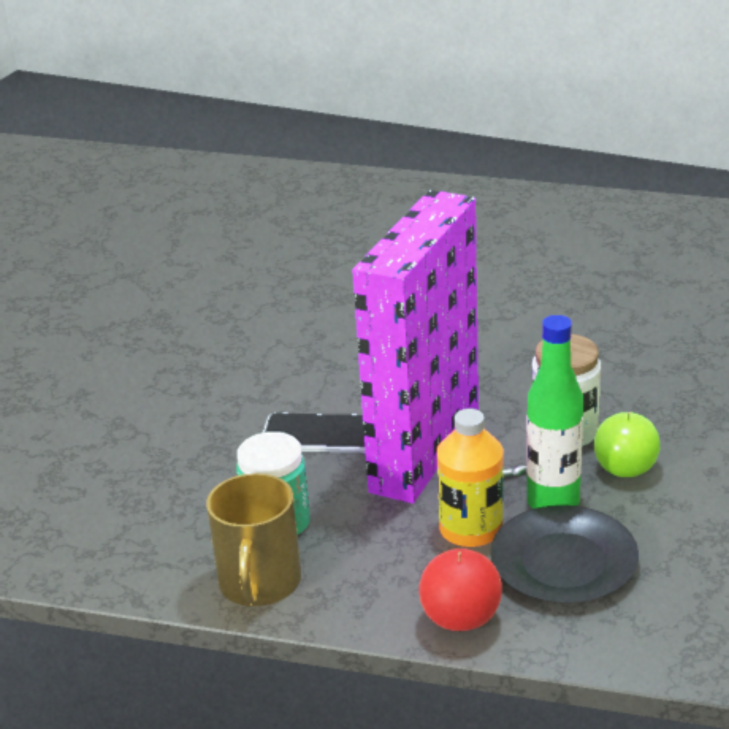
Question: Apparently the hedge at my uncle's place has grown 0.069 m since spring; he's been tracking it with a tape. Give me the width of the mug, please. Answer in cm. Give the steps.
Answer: Distance ≈ 142.5 cm
Opposite edges: (212, 545), (297, 533)
Apparent size = √((297 − 212)² + (545 − 533)²) = 86 px
Focal length ≈ 1420 px
True size = distance × apparent size ÷ focal length = 142.5 × 86 ÷ 1420 = 8.6 cm
